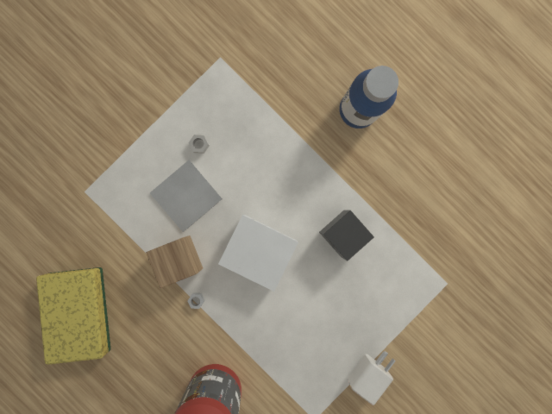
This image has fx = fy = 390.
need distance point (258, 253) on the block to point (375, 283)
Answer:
14.4 cm
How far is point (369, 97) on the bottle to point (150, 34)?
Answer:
26.5 cm
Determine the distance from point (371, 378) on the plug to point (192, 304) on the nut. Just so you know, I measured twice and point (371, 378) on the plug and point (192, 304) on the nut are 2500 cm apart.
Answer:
About 21.1 cm, going by the photo. Is 2500 cm a typo?
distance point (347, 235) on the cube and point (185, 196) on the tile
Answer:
18.6 cm
